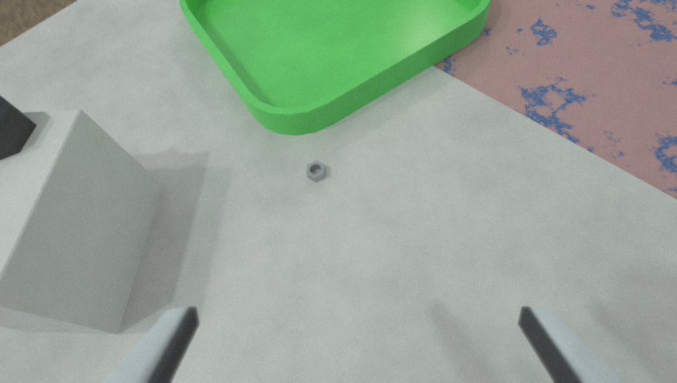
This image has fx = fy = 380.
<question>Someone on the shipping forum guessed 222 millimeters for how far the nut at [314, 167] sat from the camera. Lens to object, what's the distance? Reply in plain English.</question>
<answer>The distance between the lens and the nut at [314, 167] is 280 millimeters.</answer>
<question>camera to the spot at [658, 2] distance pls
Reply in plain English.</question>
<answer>The spot at [658, 2] sits 323 millimeters from the camera.</answer>
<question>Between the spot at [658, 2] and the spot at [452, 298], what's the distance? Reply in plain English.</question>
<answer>A straight line from the spot at [658, 2] to the spot at [452, 298] would be 316 millimeters long.</answer>
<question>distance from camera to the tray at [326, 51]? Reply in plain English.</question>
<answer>The camera is separated from the tray at [326, 51] by 337 millimeters.</answer>
